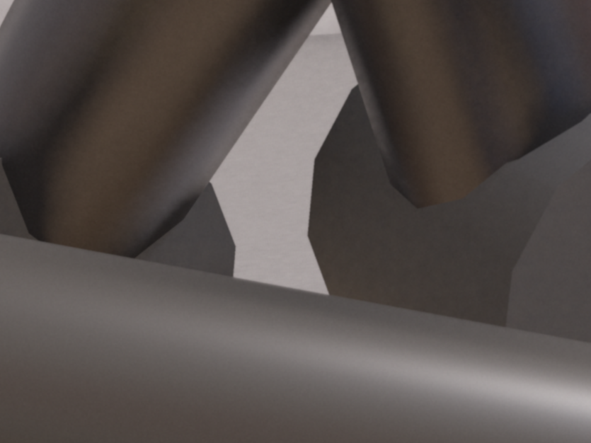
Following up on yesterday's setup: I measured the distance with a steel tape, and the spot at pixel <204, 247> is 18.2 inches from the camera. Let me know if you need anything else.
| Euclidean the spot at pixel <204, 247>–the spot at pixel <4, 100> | 2.3 inches. |
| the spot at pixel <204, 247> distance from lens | 18.2 inches. |
